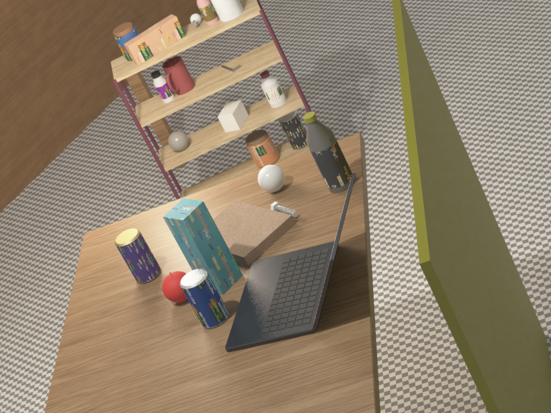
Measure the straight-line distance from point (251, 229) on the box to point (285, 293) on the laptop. Around 0.31m
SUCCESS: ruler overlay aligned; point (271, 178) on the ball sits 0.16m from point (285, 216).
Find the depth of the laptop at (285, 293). Around 3.42m
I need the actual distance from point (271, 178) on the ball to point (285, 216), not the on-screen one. 0.16m
